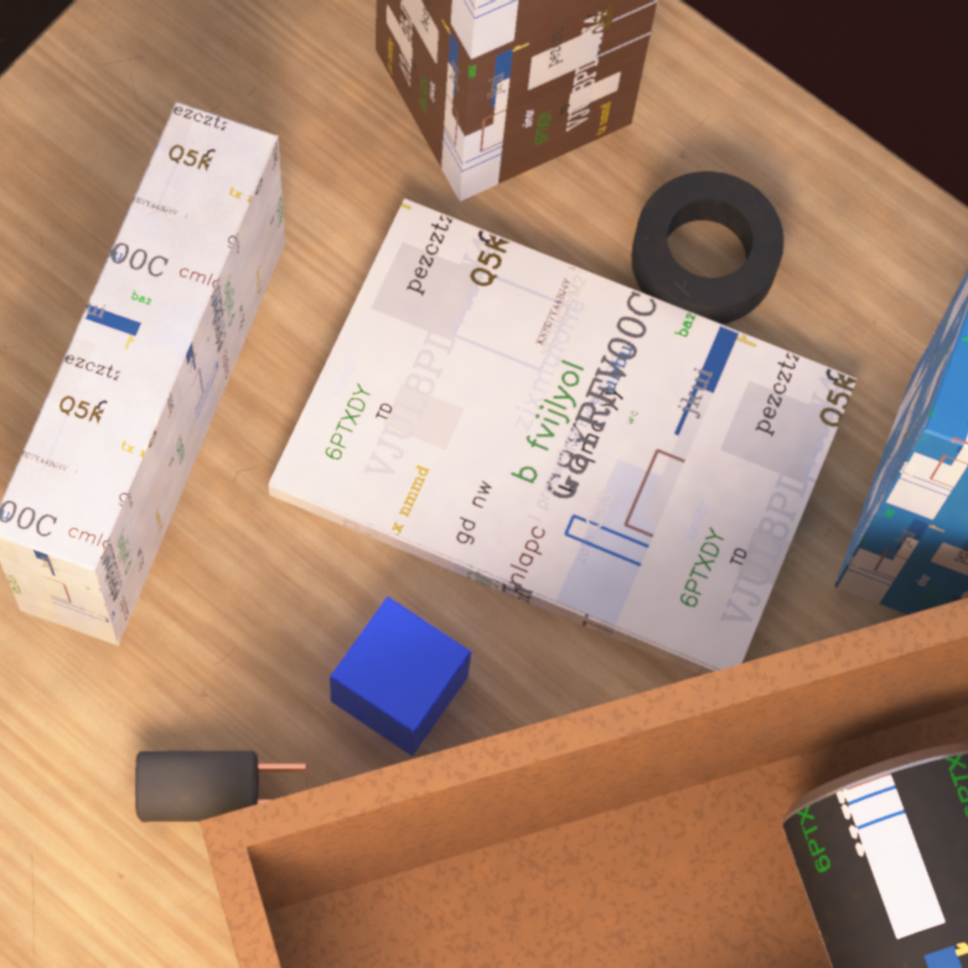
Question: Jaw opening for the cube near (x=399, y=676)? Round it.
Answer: about 4 cm

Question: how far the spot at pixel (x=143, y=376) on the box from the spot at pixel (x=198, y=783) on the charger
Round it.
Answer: about 14 cm

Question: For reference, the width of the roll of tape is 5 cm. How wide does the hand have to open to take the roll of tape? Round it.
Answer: 5 cm

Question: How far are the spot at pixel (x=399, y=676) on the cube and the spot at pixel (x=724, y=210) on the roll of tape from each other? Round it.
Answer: about 21 cm

